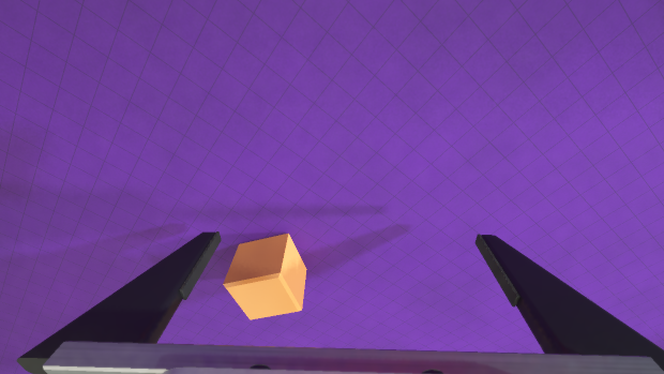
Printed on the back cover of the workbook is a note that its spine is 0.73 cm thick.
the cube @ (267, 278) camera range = 11.2 cm.
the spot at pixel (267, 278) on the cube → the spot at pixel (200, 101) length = 7 cm.
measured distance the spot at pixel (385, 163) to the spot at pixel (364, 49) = 4.2 cm.
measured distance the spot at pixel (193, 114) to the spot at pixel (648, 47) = 15.2 cm.
